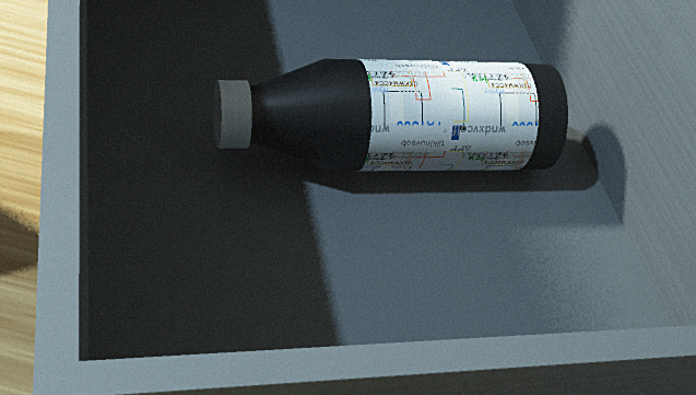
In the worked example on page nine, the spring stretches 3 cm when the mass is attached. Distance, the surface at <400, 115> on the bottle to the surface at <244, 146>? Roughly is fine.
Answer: 7 cm
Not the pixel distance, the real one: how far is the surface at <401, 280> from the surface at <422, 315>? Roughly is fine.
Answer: 2 cm
